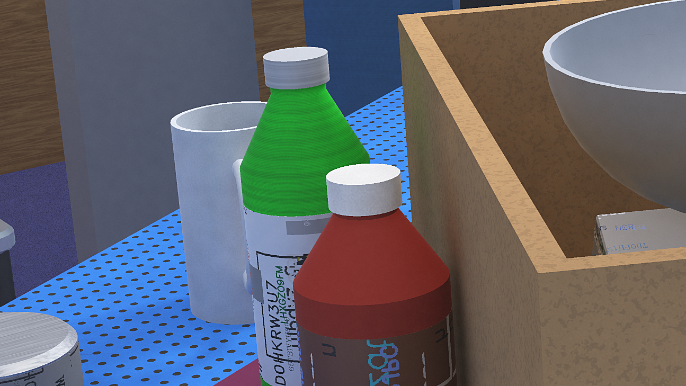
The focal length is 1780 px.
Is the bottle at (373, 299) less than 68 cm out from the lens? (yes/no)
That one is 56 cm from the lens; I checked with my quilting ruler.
yes
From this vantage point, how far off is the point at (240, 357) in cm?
roughly 74.6 cm
